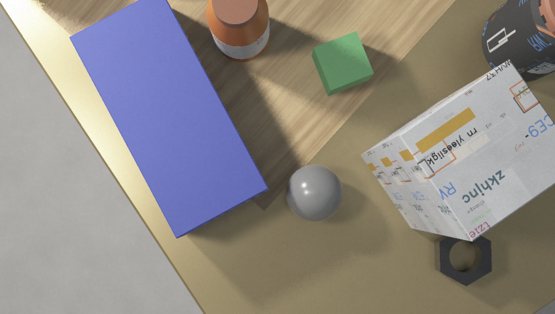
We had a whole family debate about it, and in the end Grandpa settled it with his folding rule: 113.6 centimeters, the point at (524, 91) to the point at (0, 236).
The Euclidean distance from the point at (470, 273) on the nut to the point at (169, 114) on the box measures 25.8 centimeters.
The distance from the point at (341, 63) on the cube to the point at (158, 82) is 13.9 centimeters.
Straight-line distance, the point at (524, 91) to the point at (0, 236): 113.6 centimeters.
